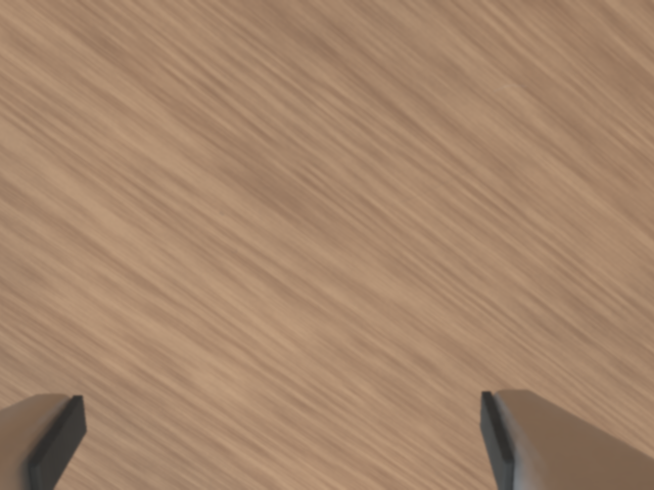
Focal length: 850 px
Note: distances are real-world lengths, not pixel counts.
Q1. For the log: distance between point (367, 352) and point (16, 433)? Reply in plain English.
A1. They're about 104 millimetres apart.

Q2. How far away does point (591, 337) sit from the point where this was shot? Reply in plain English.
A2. About 201 millimetres.

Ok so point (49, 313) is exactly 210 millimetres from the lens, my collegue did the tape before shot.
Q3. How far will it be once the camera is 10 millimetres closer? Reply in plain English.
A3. That comes to 200 millimetres.

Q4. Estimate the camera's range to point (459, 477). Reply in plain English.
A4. It's 218 millimetres away.

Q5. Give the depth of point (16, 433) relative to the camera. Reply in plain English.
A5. The camera is 118 millimetres from point (16, 433).

